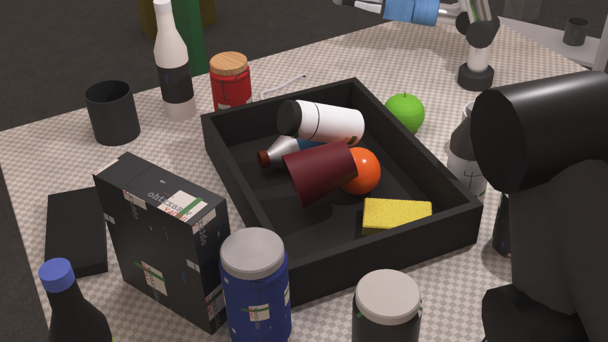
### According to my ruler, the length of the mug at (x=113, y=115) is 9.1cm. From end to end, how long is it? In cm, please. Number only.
9.1

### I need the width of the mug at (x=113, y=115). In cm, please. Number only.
5.9

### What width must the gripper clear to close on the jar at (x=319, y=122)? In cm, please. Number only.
4.2

